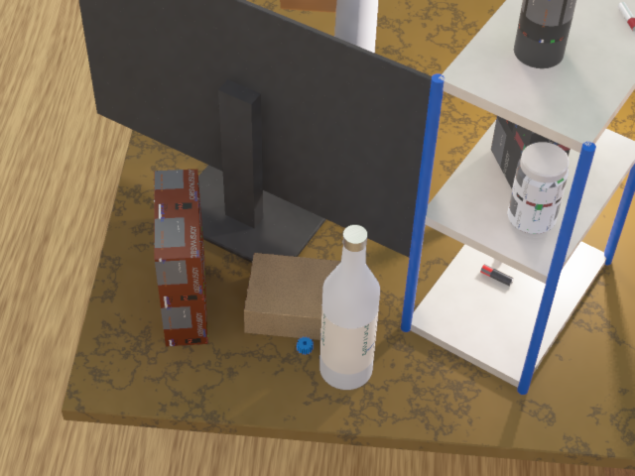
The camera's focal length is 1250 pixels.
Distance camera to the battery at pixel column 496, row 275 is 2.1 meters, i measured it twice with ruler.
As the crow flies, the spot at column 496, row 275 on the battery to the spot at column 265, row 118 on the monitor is 0.47 meters.
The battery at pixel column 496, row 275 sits 2.1 meters from the camera.
